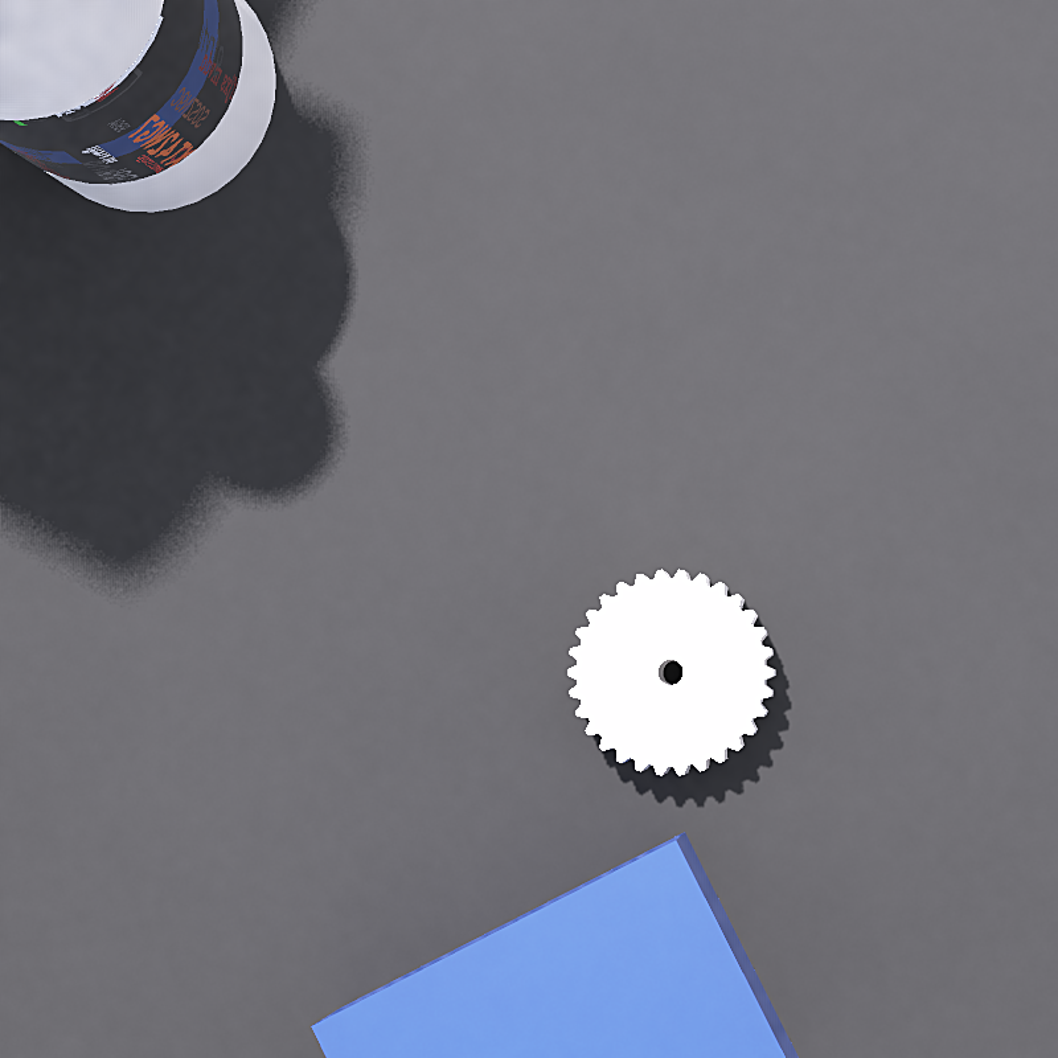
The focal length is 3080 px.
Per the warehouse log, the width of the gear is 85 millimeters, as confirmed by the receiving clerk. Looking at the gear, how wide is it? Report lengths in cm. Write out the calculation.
Real span = 8.5 cm (as stated)
No estimate is needed, so the answer is 8.5 cm.
